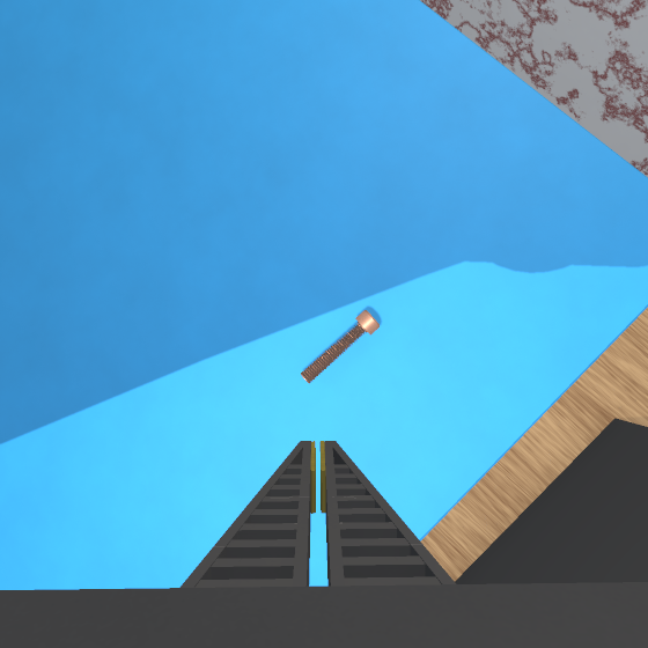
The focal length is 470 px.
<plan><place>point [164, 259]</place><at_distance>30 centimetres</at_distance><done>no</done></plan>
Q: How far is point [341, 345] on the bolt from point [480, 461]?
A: Roughly 14 centimetres.
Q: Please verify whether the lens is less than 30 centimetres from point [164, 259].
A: no
